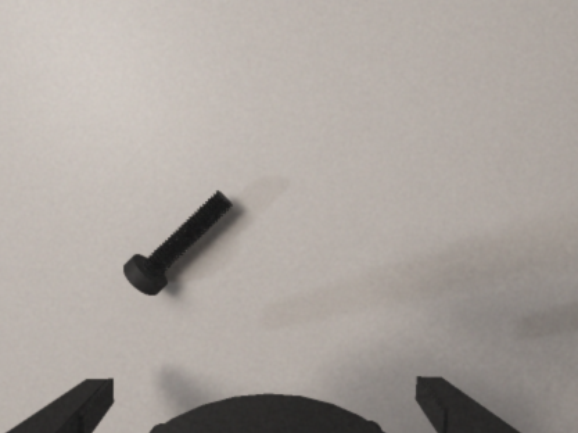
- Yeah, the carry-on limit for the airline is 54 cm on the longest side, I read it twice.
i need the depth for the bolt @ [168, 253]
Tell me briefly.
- About 13.7 cm from the camera.
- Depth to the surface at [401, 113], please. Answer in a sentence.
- It's about 14.5 cm away.
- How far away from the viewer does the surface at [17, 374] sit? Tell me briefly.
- About 14.9 cm from the camera.
